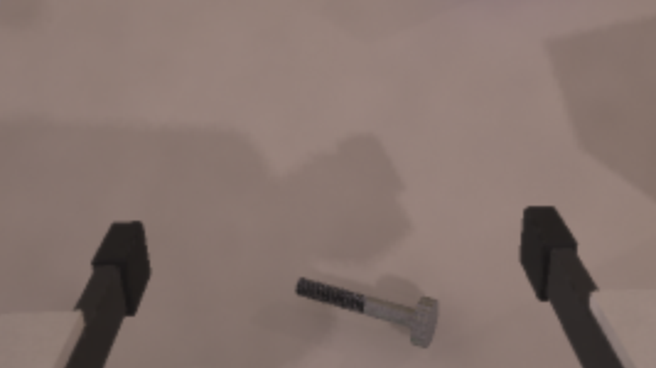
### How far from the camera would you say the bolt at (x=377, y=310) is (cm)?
20.5 cm

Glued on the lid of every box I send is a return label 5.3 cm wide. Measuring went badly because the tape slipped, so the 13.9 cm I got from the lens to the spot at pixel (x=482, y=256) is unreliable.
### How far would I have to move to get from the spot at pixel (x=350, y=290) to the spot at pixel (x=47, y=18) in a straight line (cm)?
21.4 cm

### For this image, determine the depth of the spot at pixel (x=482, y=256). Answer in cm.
21.3 cm

